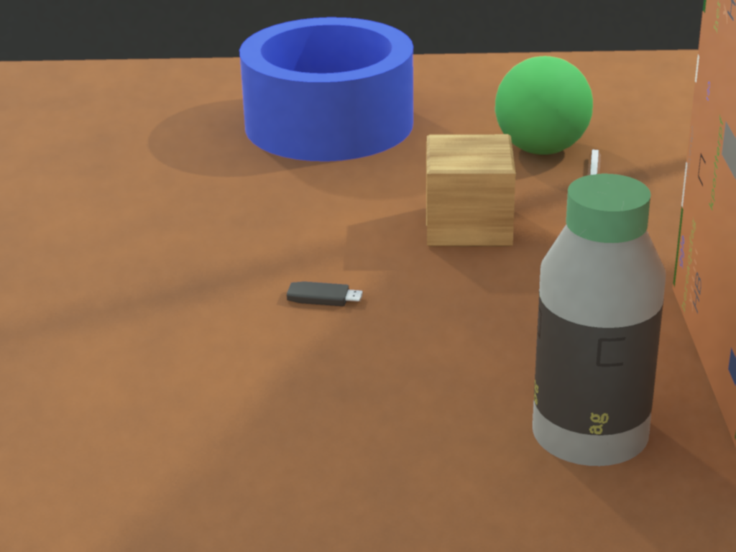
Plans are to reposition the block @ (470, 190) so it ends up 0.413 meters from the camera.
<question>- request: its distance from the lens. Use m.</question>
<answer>0.674 meters</answer>
